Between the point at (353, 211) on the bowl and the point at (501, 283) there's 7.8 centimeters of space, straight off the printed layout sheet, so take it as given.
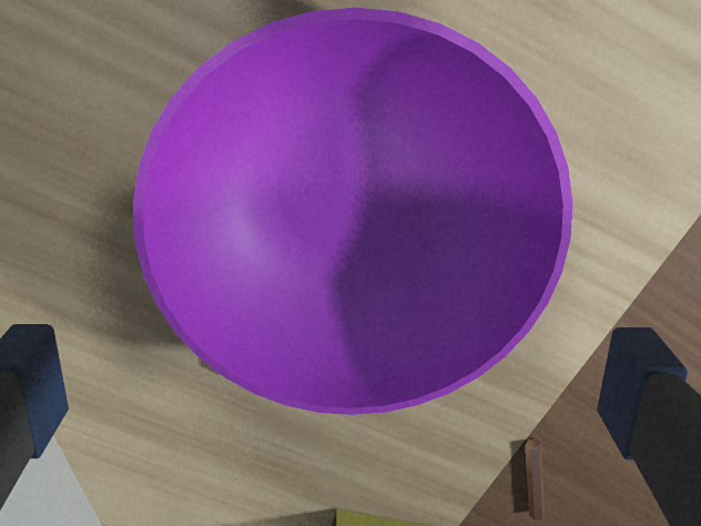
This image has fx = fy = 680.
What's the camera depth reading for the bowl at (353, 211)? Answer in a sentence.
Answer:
The depth is 33 centimeters.
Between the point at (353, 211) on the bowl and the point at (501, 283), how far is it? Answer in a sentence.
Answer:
That's given as 7.8 centimeters.
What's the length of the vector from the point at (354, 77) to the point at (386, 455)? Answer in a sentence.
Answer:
I get 22.2 centimeters.
